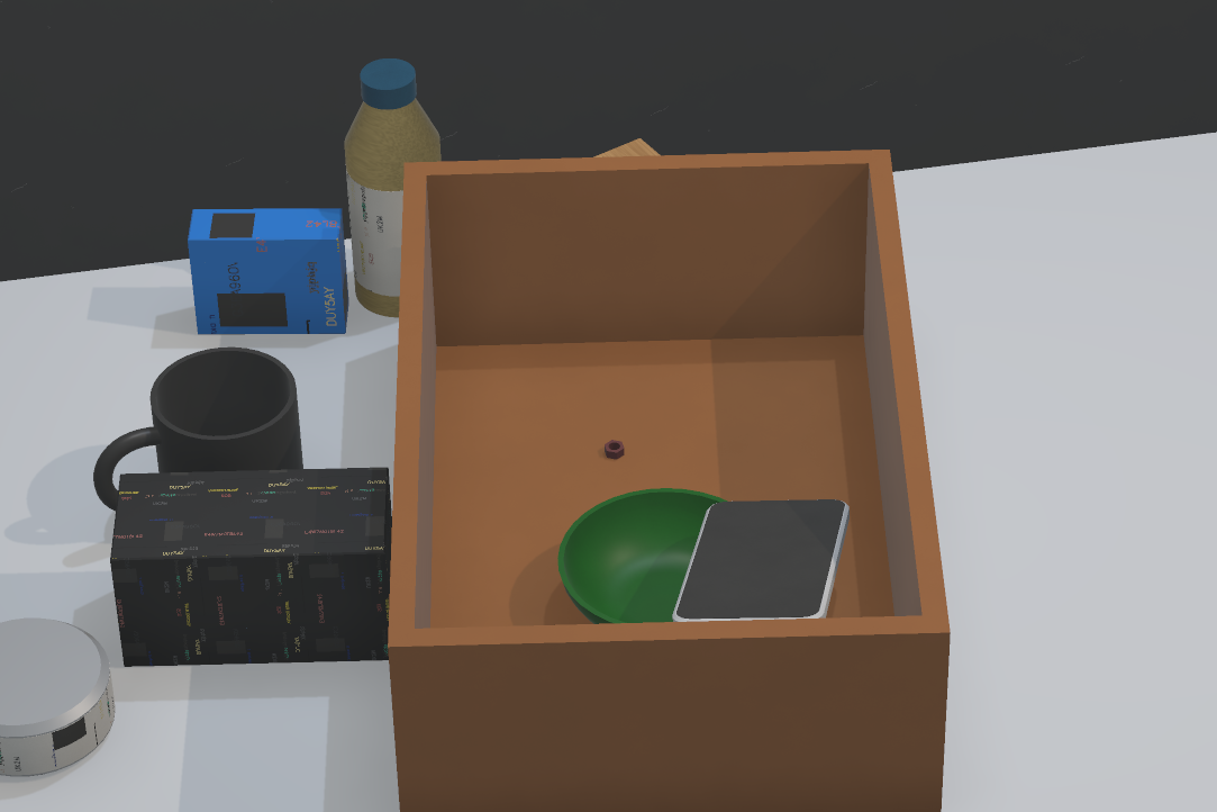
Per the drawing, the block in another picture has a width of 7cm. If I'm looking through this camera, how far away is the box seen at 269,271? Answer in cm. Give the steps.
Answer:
Actual size: about 8.5 cm
Edges: (191, 272), (345, 270)
Size in pixels = sqrt((345 - 191)^2 + (272 - 270)^2) = 154 px
Focal length: about 3970 px
Depth = focal length * actual size / size in pixels = 3970 * 8.5 / 154 = 219.1 cm
